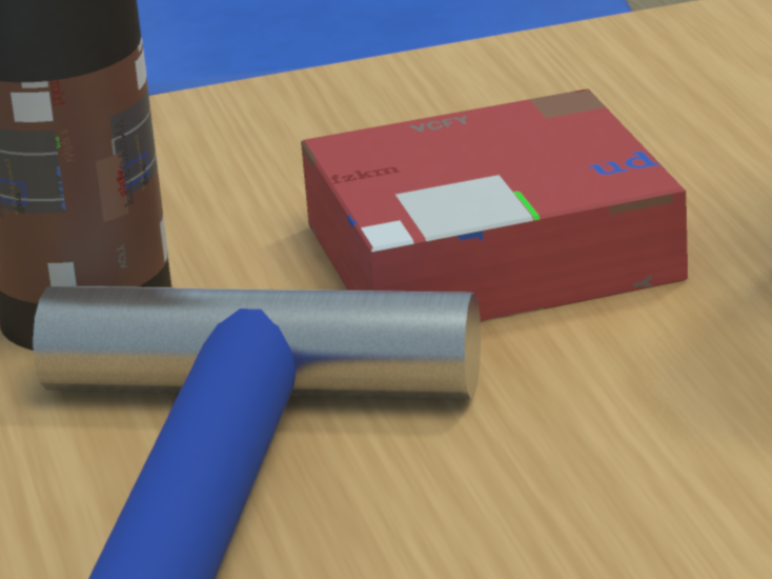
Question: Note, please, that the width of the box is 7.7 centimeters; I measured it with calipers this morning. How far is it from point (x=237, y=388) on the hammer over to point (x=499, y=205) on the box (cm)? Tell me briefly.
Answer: 7.9 cm

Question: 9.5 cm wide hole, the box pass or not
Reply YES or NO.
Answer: YES.

